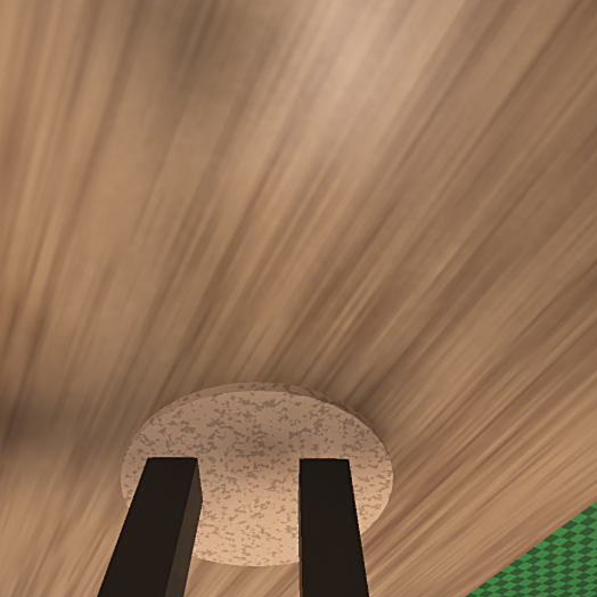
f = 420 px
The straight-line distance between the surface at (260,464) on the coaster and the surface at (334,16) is 13 cm.
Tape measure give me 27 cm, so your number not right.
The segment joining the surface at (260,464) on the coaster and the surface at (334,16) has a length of 27 cm.
